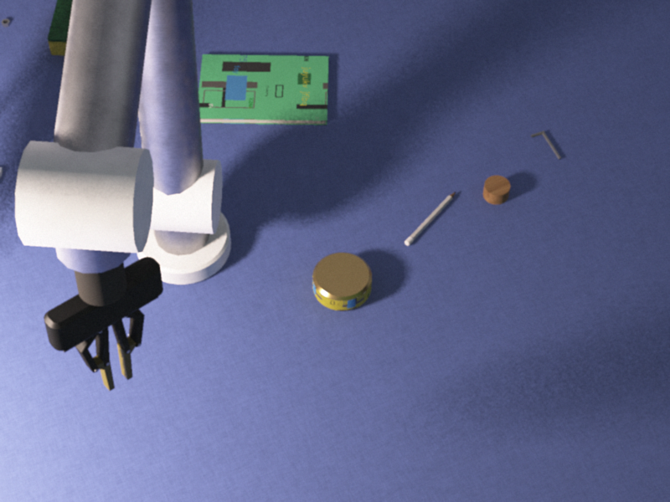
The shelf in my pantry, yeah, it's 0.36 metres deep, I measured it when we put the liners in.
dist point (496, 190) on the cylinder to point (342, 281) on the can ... 0.29 metres
